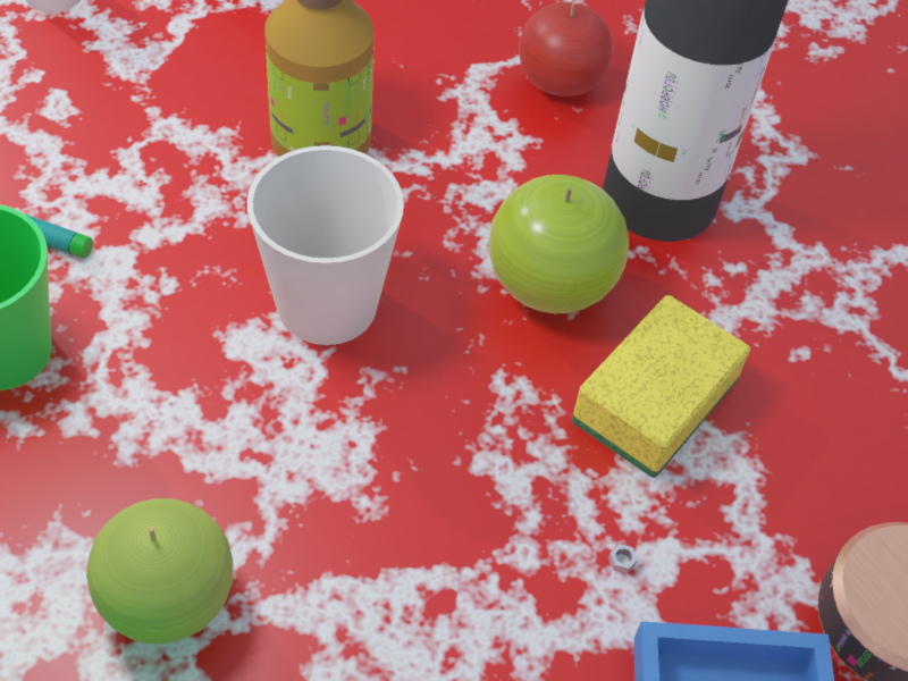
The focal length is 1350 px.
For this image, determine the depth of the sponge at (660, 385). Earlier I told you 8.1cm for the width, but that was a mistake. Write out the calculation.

Physical size ≈ 6.3 cm
Opposite edges: (618, 347), (703, 420)
Size in pixels = √((703 - 618)² + (420 - 347)²) = 112 px
Depth = focal length · physical size / size in pixels = 1350 · 6.3 / 112 = 75.9 cm
